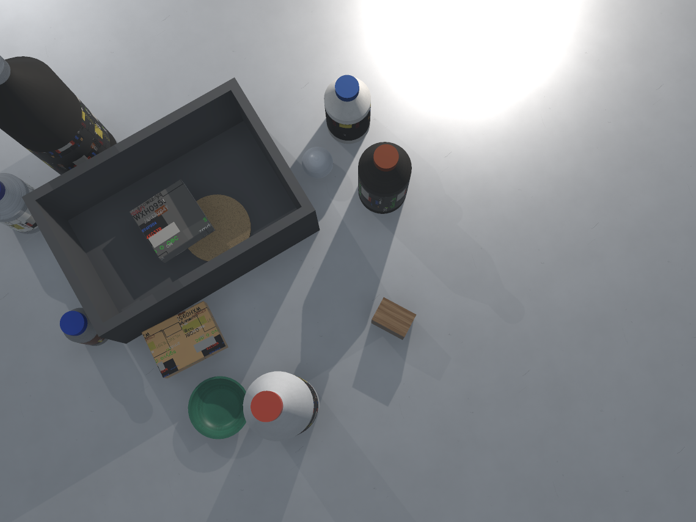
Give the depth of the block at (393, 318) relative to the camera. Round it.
Relative to the camera, the block at (393, 318) sits at a depth of 108 centimeters.
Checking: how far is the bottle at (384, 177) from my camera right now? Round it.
Relative to the camera, the bottle at (384, 177) sits at a depth of 102 centimeters.
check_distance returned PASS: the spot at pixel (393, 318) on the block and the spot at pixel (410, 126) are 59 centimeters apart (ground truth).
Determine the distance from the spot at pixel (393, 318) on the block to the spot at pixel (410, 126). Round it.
The straight-line distance between the spot at pixel (393, 318) on the block and the spot at pixel (410, 126) is 59 centimeters.
